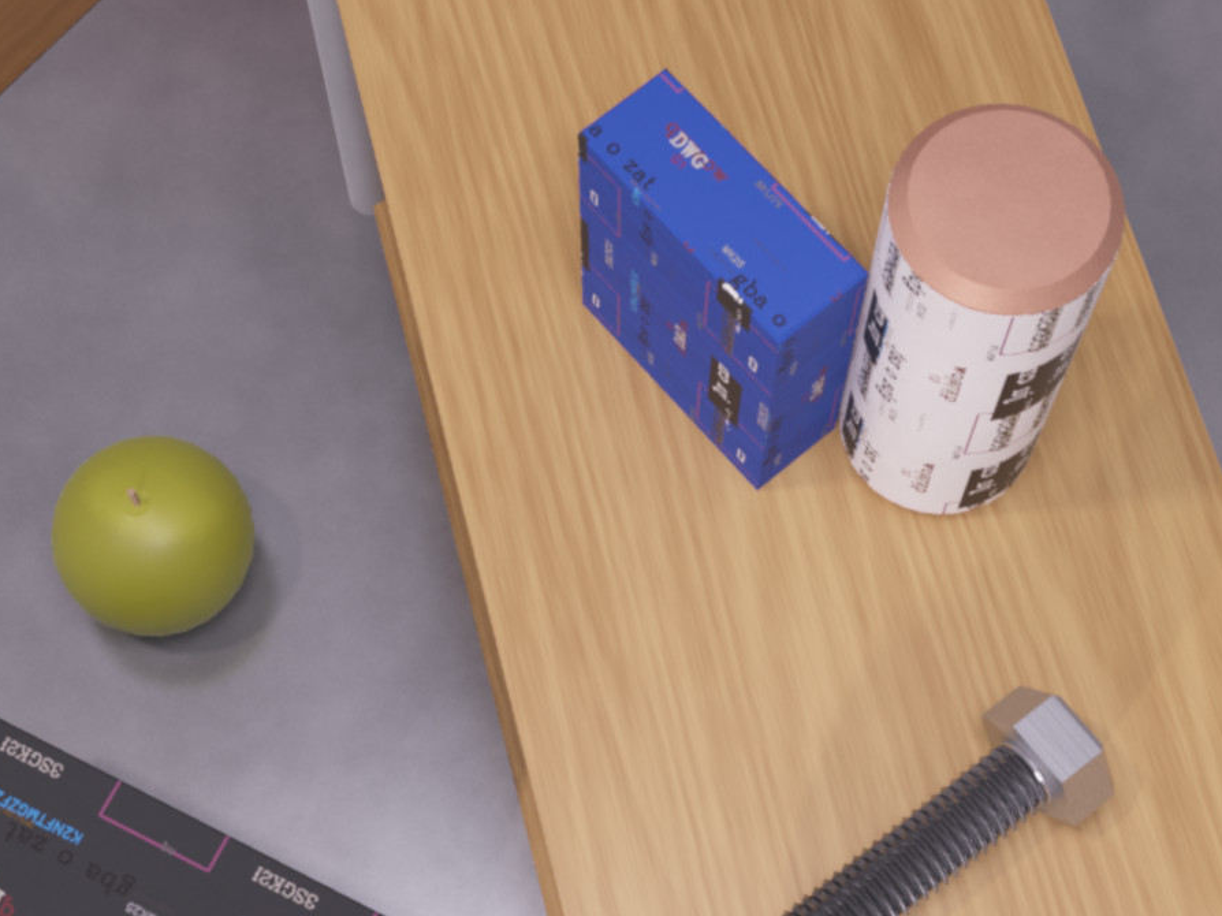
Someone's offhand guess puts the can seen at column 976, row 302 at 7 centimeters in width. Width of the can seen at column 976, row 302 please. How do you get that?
Distance ≈ 56.2 cm
Edge pixels: (868, 283), (1081, 336)
Span in pixels = √((1081 - 868)² + (336 - 283)²) = 219 px
Focal length ≈ 2430 px
True span = distance × span in pixels / focal length = 56.2 × 219 / 2430 = 5.1 cm
